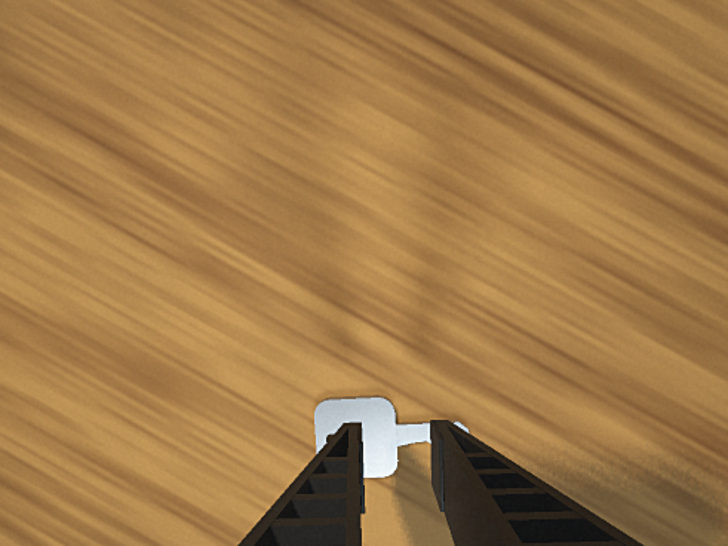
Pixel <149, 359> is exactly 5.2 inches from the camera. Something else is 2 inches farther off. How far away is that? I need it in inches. 7.2 inches
